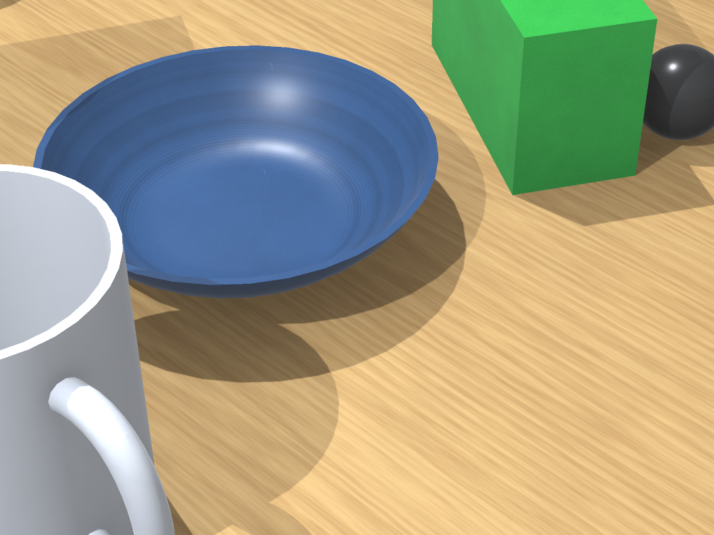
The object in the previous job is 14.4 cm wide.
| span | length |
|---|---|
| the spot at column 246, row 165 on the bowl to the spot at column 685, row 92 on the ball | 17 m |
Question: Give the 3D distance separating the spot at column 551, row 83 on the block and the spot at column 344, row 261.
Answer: Around 10.9 cm, point to point.

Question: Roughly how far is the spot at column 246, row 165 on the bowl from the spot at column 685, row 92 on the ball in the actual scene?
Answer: Roughly 16.8 cm. The 17 m figure must have the wrong number or unit.

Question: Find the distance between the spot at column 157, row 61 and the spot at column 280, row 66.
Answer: Roughly 4.8 cm.

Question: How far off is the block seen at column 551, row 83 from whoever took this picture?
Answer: It's roughly 53.4 cm from the lens.

